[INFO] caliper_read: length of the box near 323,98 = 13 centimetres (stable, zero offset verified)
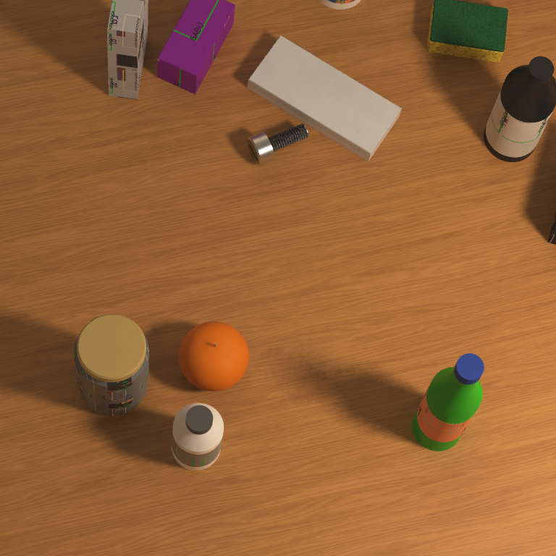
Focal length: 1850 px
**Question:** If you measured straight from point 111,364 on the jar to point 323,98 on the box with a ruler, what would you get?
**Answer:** 34 centimetres

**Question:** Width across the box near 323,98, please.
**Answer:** 6 centimetres wide.

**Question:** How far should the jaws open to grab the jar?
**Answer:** 6 centimetres

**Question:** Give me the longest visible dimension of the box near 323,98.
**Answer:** 13 centimetres.

